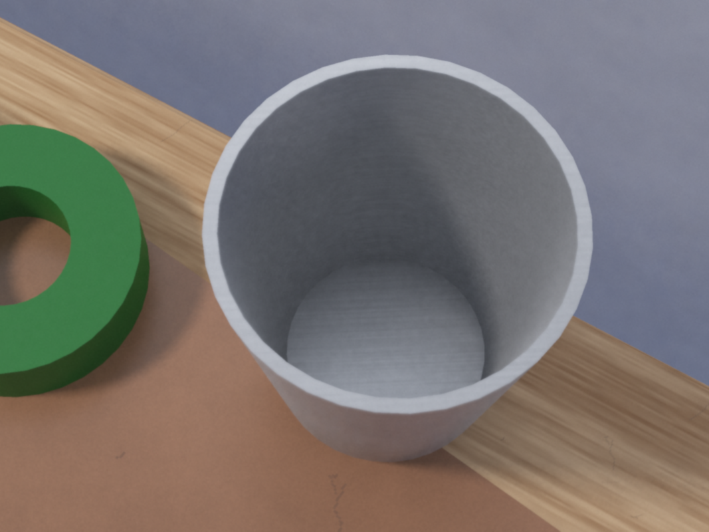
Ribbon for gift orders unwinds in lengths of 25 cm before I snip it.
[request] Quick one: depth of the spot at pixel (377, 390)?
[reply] Seen from the camera, the spot at pixel (377, 390) lies at a depth of 37.7 cm.
